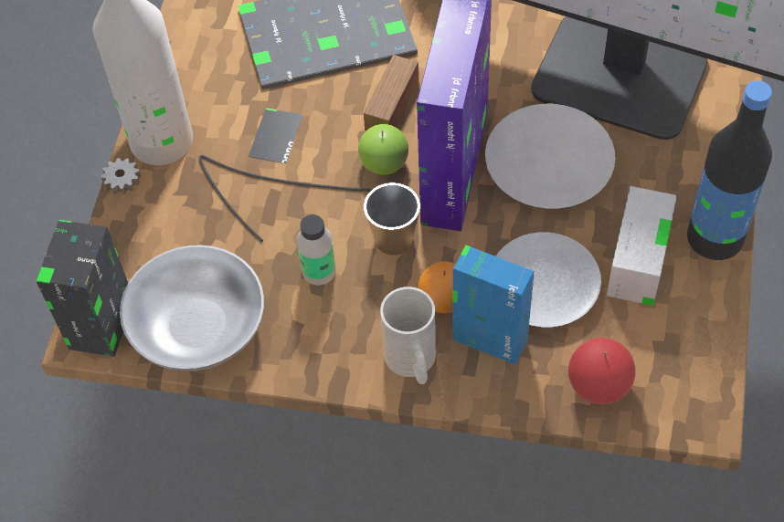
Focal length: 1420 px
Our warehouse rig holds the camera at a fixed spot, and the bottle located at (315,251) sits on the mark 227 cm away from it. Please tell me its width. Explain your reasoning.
Distance from the camera = 227.0 cm (given)
Opposite edges: (298, 252), (332, 247)
Apparent span = sqrt((332 - 298)**2 + (252 - 247)**2) = 34 px
Real span = distance from the camera * apparent span / focal length = 227.0 * 34 / 1420 = 5.4 cm
